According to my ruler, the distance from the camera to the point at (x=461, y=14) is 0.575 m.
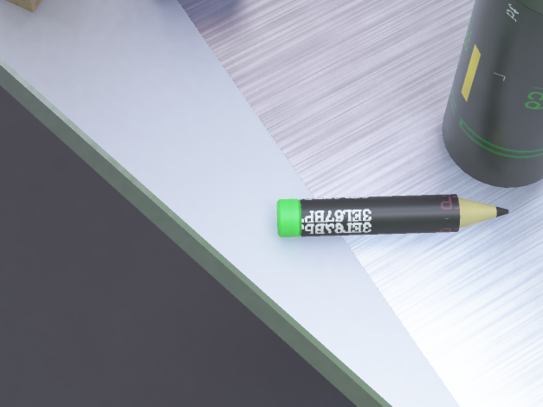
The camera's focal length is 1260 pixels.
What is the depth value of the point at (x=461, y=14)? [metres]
0.575 m
